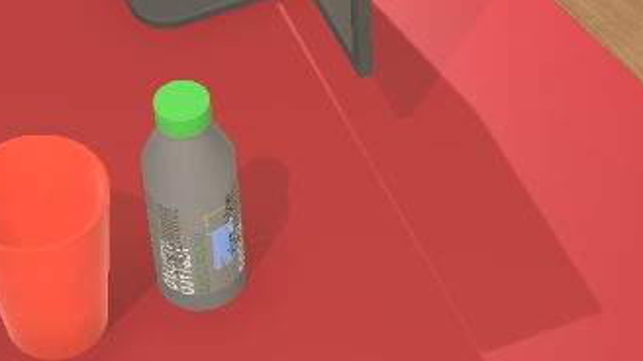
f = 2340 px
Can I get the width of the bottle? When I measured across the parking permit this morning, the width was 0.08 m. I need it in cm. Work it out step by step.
Depth ≈ 127.7 cm
Edges: (147, 200), (239, 190)
Span in pixels = √((239 − 147)² + (200 − 190)²) = 93 px
Real span = depth × span in pixels / focal length = 127.7 × 93 / 2340 = 5.1 cm
